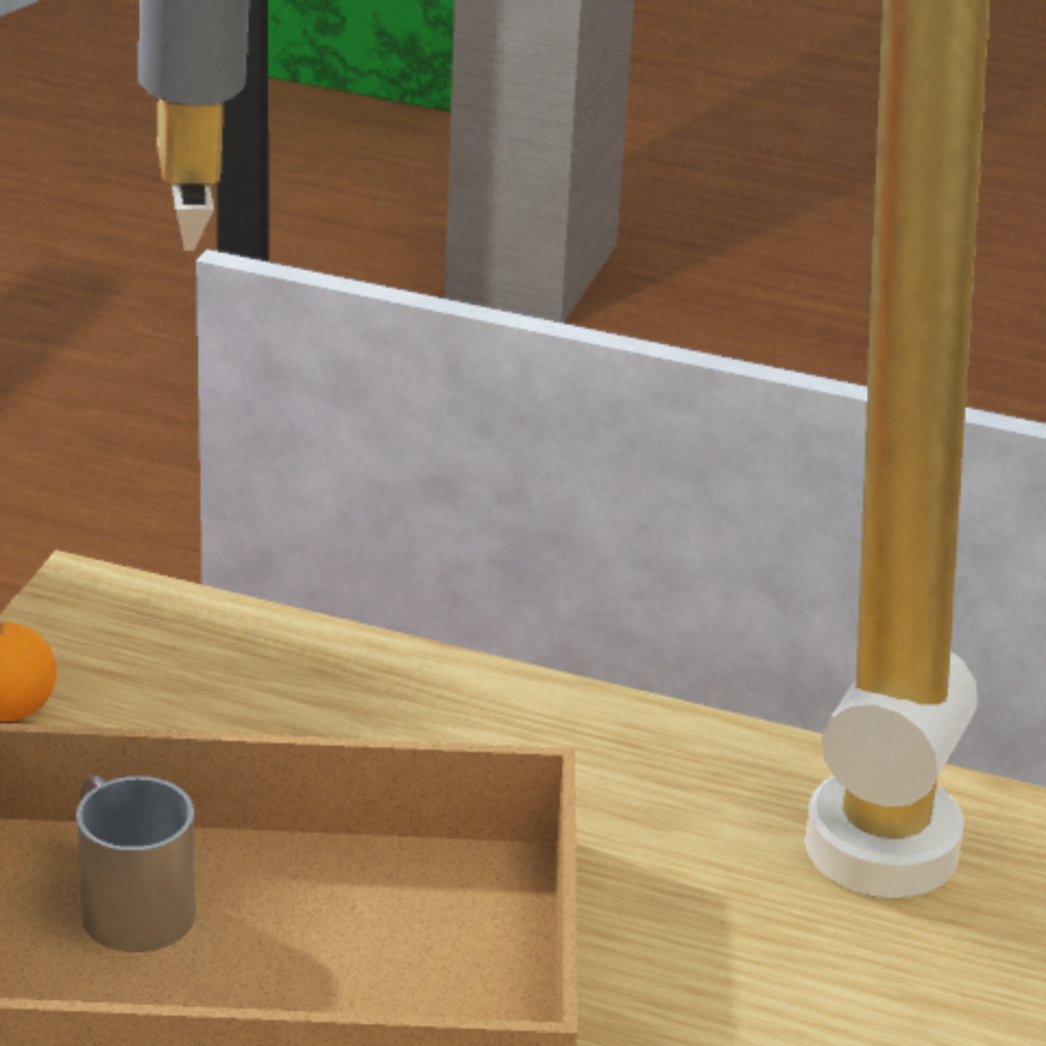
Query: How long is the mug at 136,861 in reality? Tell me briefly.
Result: It's 11 cm long.
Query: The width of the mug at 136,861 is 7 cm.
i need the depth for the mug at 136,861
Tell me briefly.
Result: Depth: 179 cm.
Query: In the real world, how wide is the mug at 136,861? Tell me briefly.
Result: 7 cm wide.
